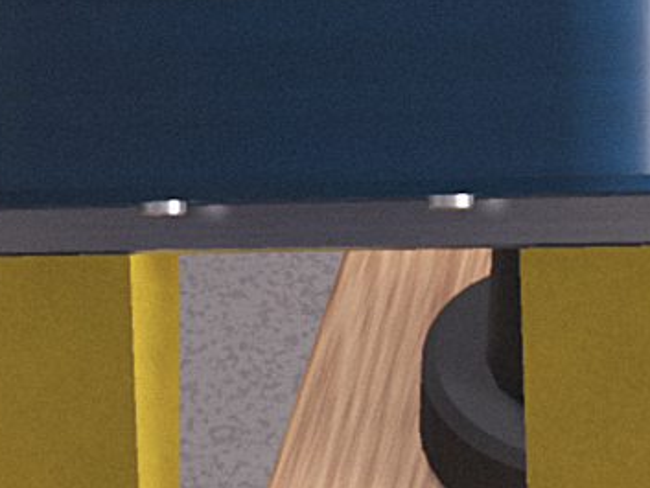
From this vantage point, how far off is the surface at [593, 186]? Roughly 0.287m.
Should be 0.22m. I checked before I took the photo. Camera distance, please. 0.22m.
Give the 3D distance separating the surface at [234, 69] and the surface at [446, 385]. Roughly 0.373m.
